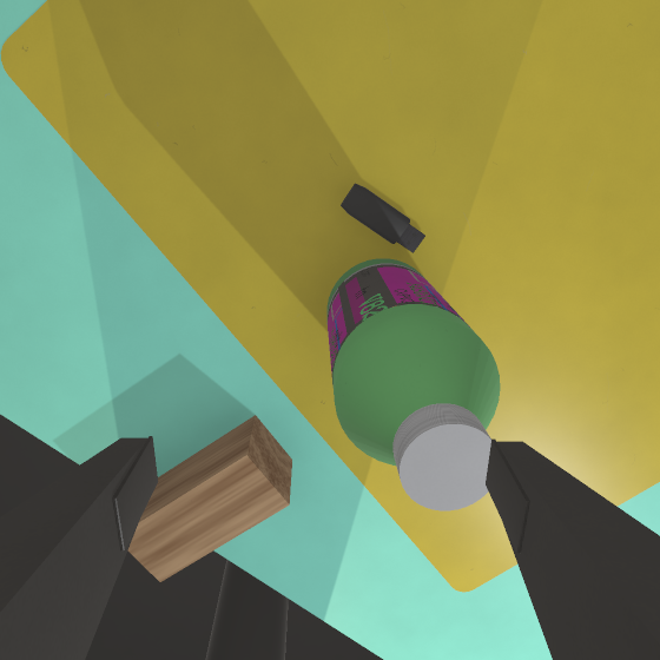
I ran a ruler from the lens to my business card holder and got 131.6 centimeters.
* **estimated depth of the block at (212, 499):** 29 centimeters
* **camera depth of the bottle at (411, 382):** 17.1 centimeters
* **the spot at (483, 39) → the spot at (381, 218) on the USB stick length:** 10.2 centimeters
